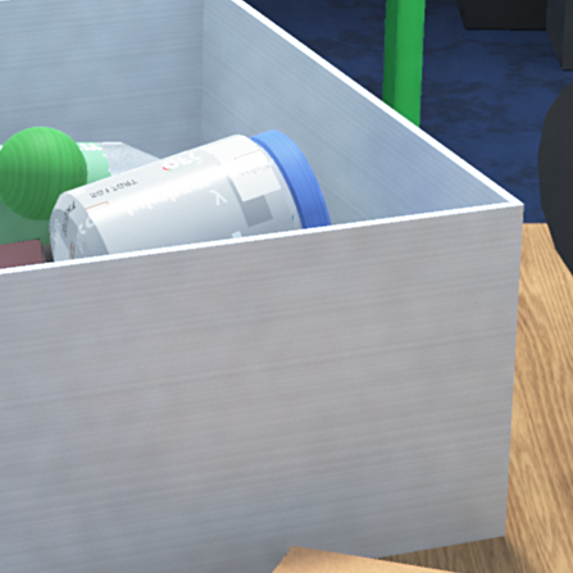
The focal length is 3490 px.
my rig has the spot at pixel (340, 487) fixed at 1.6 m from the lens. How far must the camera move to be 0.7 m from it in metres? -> 0.9 m
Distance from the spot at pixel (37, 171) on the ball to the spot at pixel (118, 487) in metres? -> 0.19 m
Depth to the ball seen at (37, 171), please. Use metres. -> 1.66 m
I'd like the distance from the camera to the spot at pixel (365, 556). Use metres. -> 1.62 m
